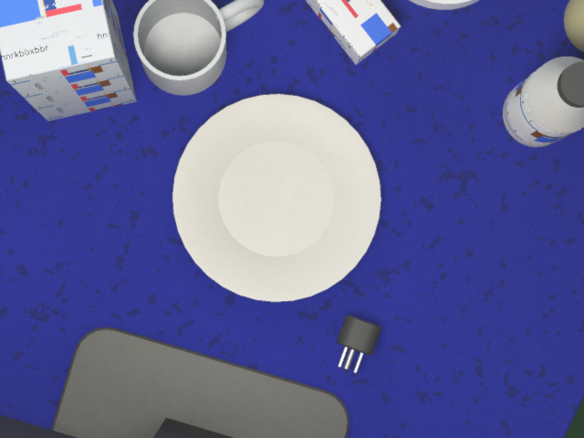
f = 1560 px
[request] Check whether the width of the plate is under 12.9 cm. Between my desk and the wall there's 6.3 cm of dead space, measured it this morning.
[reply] no
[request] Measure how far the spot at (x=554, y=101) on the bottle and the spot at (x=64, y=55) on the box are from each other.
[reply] roughly 34.2 cm
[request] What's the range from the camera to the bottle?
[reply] roughly 108.5 cm
